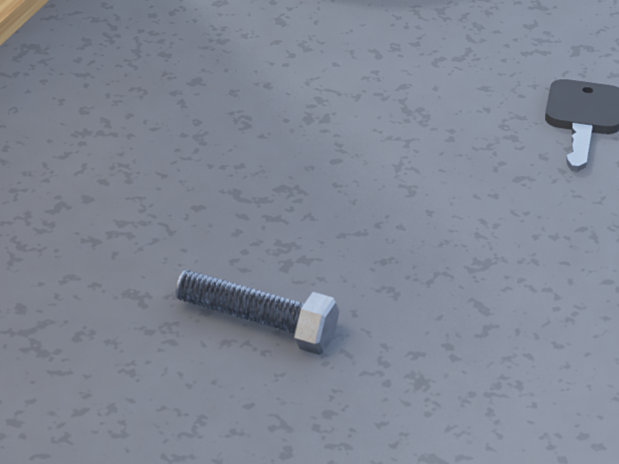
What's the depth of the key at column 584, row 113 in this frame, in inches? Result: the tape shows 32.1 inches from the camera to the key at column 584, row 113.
32.1 inches.
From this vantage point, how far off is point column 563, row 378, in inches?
27.8 inches.
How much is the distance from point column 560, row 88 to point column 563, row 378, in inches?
6.1 inches.
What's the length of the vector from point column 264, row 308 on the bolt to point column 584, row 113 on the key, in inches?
6.5 inches.
